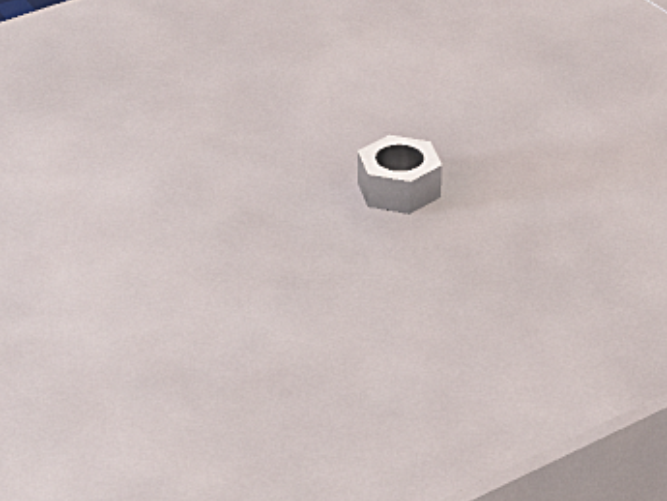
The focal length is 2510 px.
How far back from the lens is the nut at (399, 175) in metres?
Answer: 0.631
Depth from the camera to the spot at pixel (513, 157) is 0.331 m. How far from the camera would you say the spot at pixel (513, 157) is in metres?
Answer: 0.331
